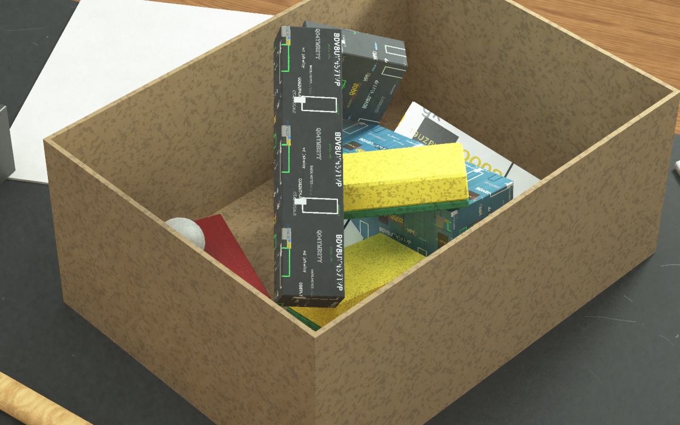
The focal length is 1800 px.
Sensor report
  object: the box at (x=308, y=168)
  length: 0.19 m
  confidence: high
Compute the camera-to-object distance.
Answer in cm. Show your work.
Real size ≈ 19.0 cm (your figure)
Edges: (308, 27), (309, 306)
Size in the image = √((309 - 308)² + (306 - 27)²) = 279 px
Depth = focal length · real size / size in the image = 1800 · 19.0 / 279 = 122.6 cm
